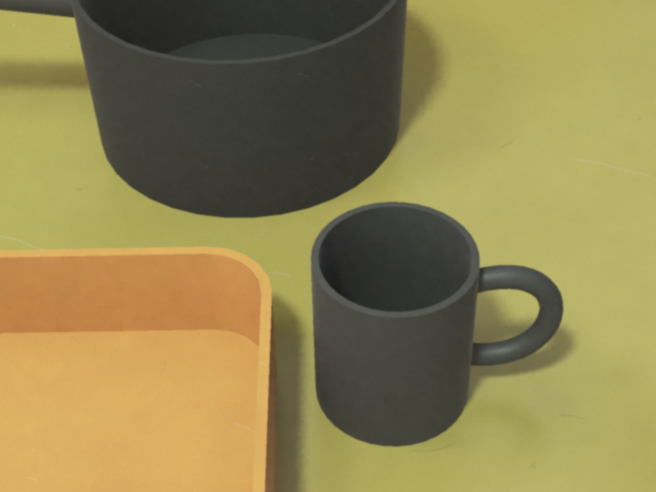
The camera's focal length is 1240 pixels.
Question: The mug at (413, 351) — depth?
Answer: ~47.8 cm

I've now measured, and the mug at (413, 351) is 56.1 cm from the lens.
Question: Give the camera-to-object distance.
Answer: 56.1 cm

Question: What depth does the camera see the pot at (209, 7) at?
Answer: ~84.9 cm

